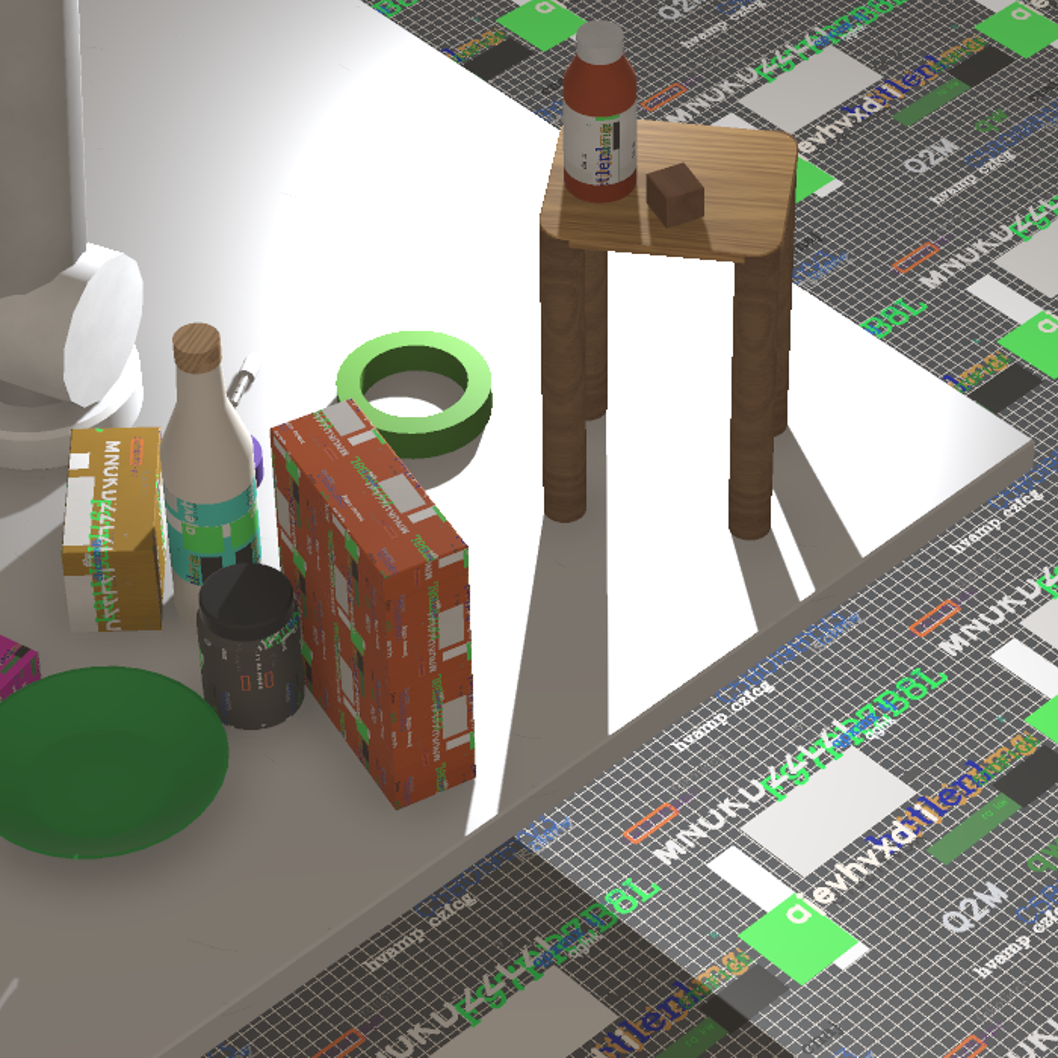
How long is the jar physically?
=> Around 11 cm, longest side.
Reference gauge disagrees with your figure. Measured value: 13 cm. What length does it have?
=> 13 cm.
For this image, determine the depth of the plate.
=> Depth: 320 cm.
